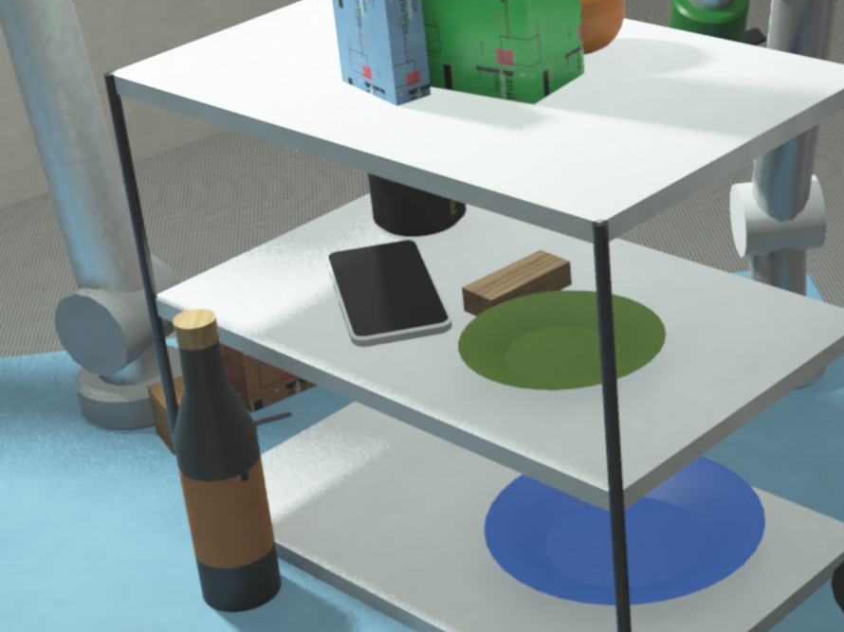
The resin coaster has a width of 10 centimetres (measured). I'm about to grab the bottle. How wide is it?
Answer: about 5.8 centimetres
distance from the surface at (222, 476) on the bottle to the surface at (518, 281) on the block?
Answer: about 25.3 centimetres
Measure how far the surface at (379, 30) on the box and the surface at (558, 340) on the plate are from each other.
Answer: about 24.9 centimetres
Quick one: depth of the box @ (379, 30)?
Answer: about 119 centimetres
